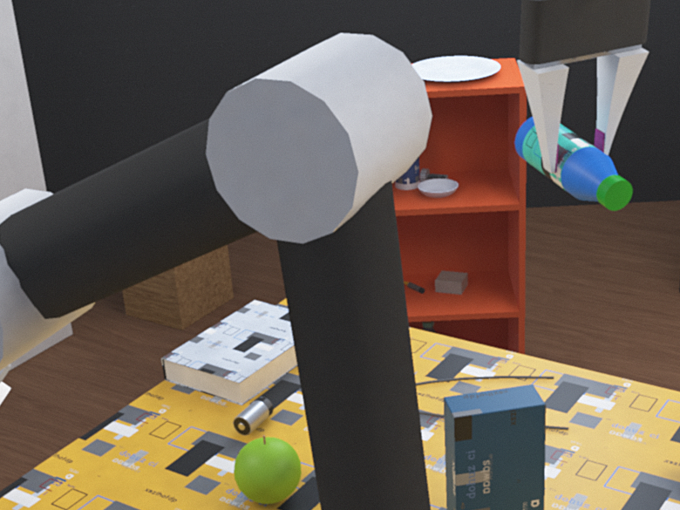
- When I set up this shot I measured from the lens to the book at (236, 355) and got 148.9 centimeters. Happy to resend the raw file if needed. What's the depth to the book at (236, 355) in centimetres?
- The camera is 148.9 centimeters from the book at (236, 355).
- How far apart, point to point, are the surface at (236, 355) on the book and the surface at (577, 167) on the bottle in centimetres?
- It comes to 58.4 centimeters.
